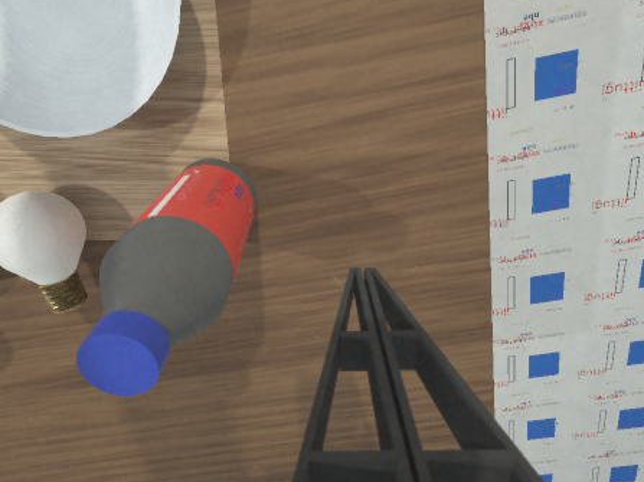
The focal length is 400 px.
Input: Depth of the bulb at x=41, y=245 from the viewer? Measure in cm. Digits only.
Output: 24.3
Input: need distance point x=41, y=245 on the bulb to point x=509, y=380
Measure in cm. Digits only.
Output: 154.3
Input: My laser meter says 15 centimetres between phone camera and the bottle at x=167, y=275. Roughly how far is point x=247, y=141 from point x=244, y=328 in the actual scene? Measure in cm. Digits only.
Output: 15
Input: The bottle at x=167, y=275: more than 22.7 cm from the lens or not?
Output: No.
